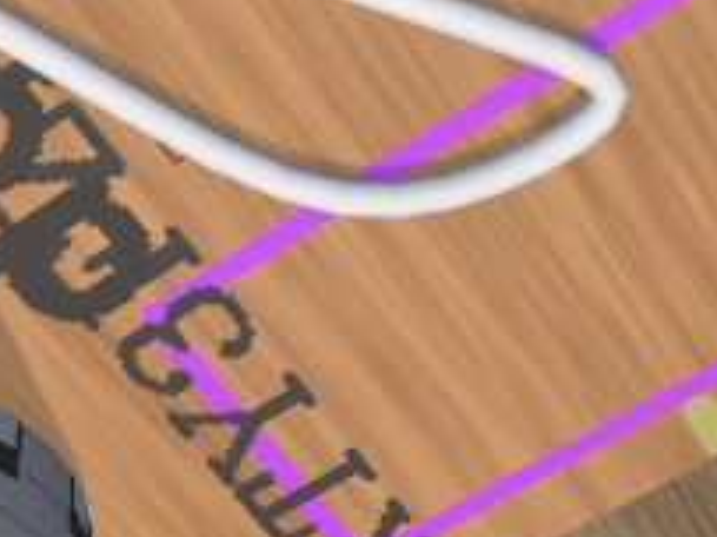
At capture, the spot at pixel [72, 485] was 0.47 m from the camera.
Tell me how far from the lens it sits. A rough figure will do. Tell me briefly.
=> The spot at pixel [72, 485] has a depth from the camera of 0.47 m.
